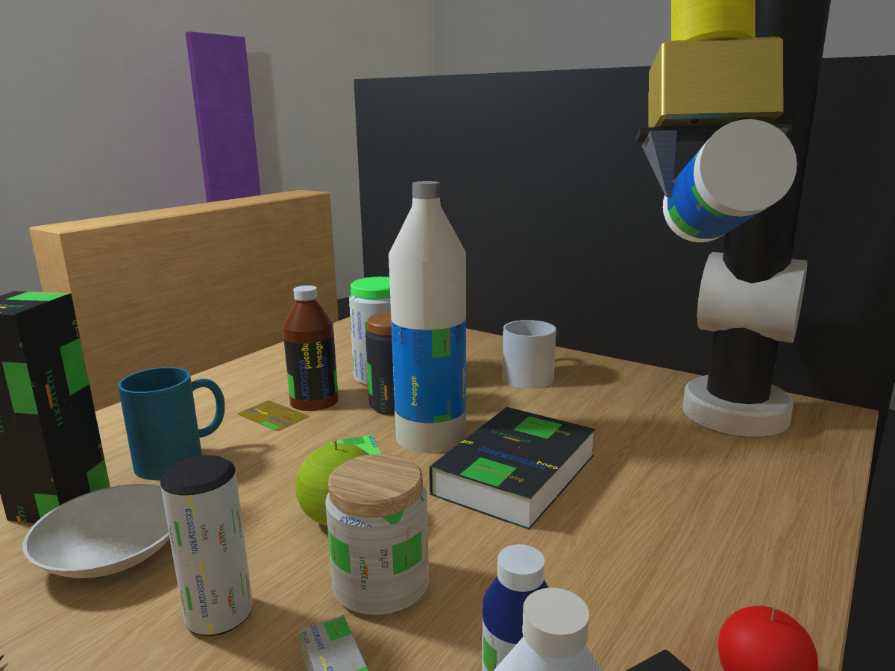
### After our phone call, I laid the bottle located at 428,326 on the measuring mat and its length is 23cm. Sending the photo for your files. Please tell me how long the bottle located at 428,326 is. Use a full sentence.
The longest visible dimension of the bottle located at 428,326 is 23cm.

